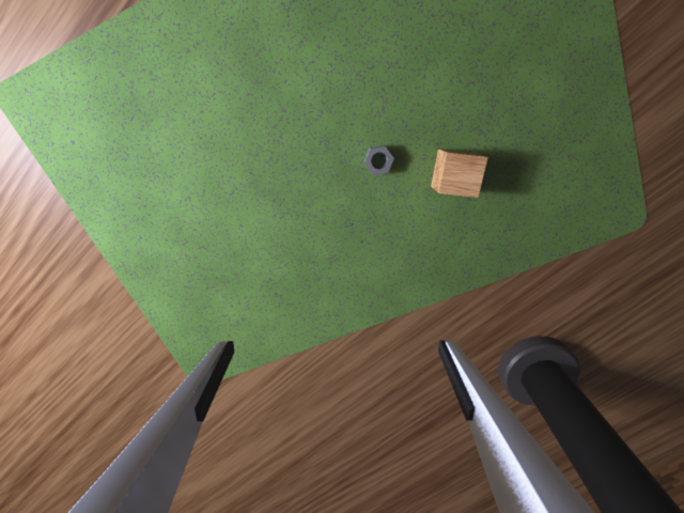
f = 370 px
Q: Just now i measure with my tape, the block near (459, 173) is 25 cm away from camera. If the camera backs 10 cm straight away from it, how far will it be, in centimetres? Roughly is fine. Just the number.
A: 35
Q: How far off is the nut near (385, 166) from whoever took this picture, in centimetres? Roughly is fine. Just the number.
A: 27
